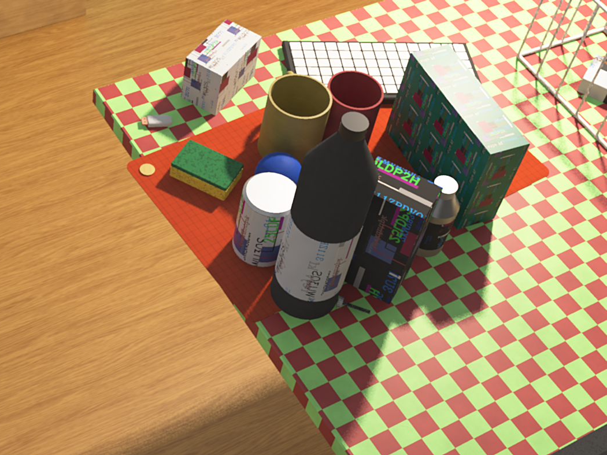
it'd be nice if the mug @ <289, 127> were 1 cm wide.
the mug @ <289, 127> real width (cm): 9
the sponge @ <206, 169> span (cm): 9
